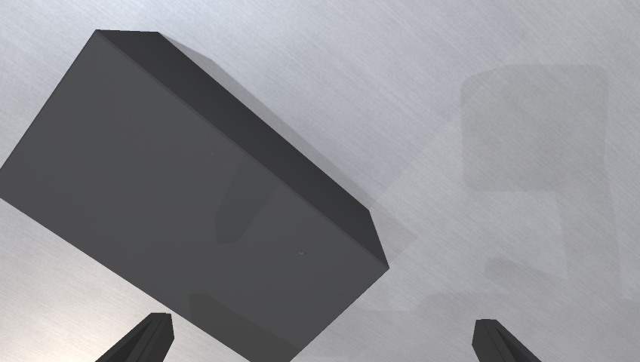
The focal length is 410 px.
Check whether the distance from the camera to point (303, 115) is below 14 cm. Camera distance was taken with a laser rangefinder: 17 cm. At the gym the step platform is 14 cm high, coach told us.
Nope
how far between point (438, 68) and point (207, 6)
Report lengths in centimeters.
9
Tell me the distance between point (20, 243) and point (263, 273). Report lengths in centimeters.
13
